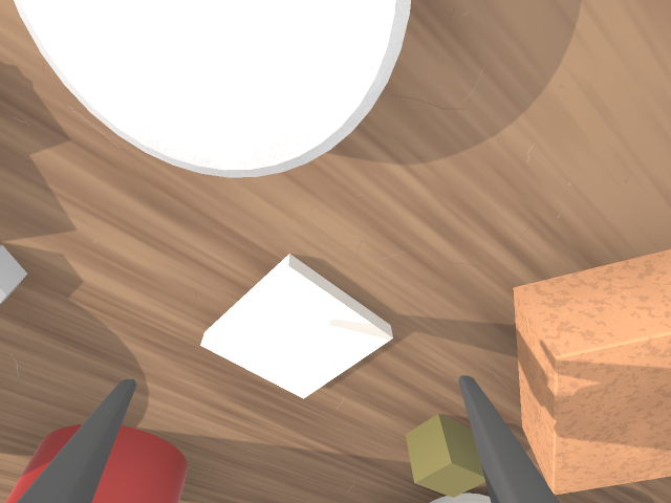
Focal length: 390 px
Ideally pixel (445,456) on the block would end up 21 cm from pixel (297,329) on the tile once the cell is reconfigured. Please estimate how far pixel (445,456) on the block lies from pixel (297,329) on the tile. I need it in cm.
11.7
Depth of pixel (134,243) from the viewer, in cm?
15.7
